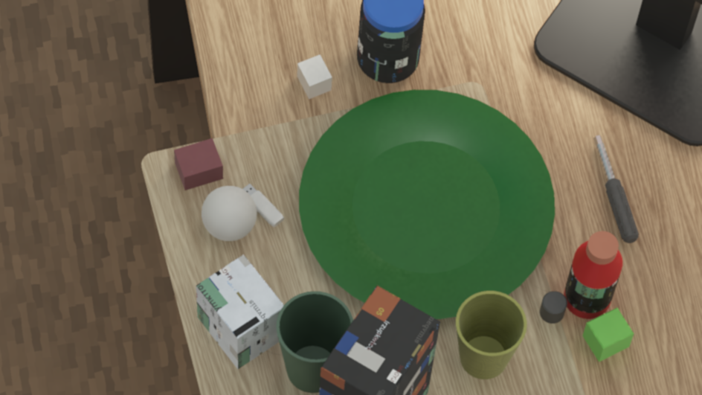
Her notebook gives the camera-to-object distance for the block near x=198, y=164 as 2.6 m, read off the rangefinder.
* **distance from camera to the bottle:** 2.48 m
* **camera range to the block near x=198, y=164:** 2.6 m
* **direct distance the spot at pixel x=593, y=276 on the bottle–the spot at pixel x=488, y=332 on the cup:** 0.13 m
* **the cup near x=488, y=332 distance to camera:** 2.54 m
